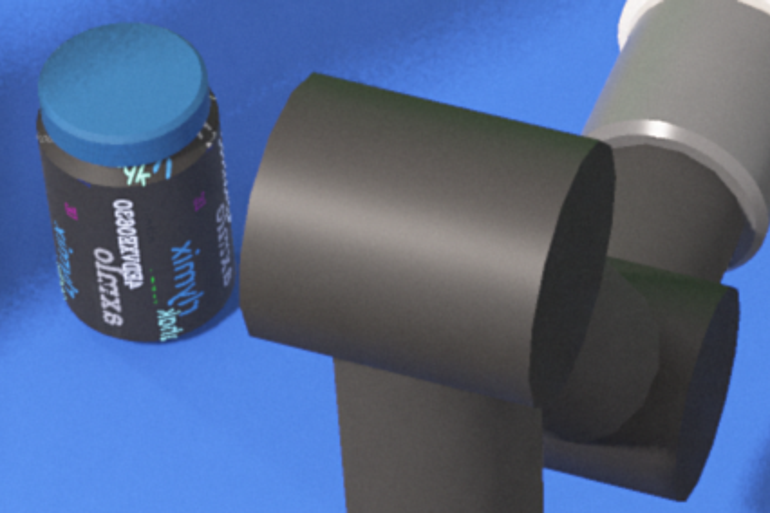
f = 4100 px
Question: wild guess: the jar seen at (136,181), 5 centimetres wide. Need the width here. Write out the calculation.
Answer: Depth ≈ 139.3 cm
Opposite edges: (47, 194), (224, 169)
Size in pixels = sqrt((224 - 47)^2 + (194 - 169)^2) = 179 px
Real size = depth * size in pixels / focal length = 139.3 * 179 / 4100 = 6.1 cm
